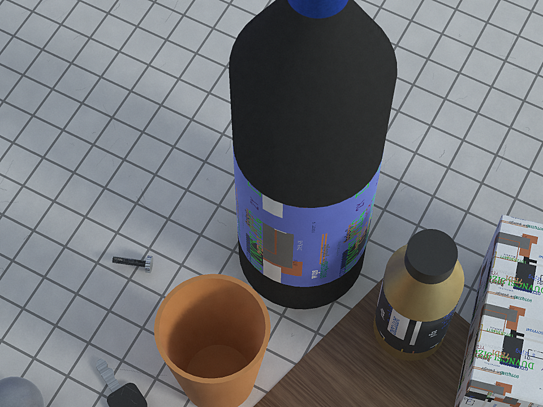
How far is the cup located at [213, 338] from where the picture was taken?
Its depth is about 76 cm.
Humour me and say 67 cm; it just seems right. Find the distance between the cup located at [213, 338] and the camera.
76 cm or so.
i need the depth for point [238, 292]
I'd say 70 cm.
